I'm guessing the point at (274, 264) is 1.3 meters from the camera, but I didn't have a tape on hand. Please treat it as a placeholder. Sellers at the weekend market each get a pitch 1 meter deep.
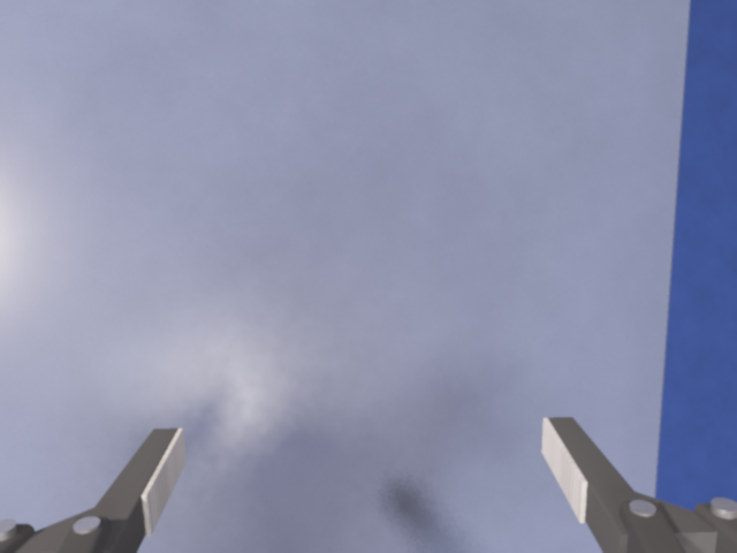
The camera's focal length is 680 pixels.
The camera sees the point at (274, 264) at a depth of 0.273 meters.
